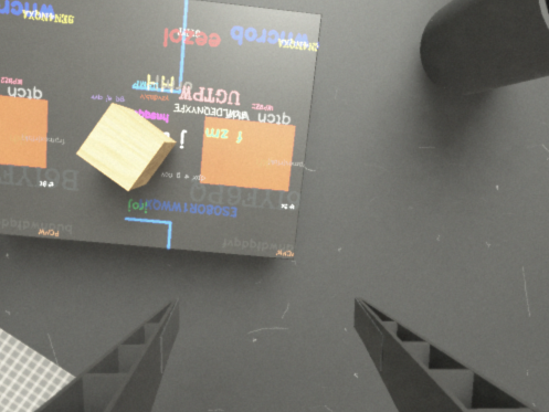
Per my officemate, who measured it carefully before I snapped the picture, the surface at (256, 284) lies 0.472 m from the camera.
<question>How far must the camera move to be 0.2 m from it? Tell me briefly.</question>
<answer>That would be 0.272 m.</answer>
